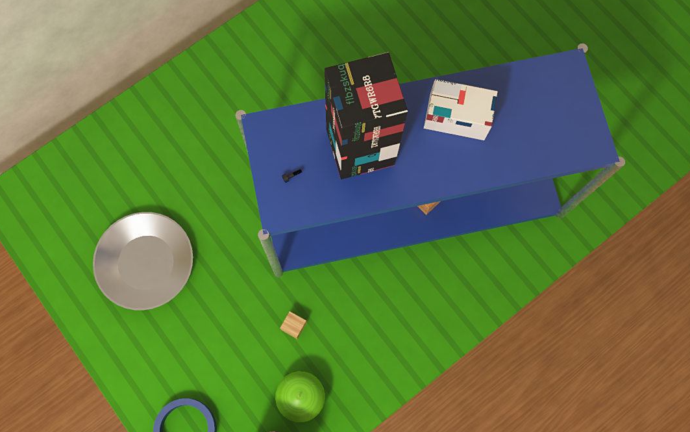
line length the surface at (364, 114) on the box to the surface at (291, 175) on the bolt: 208 millimetres
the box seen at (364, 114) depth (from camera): 842 millimetres
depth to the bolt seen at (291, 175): 1018 millimetres
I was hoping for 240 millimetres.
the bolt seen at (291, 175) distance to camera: 1018 millimetres
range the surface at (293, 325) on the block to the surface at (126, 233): 327 millimetres
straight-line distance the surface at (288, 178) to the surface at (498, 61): 561 millimetres
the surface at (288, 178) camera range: 1019 millimetres
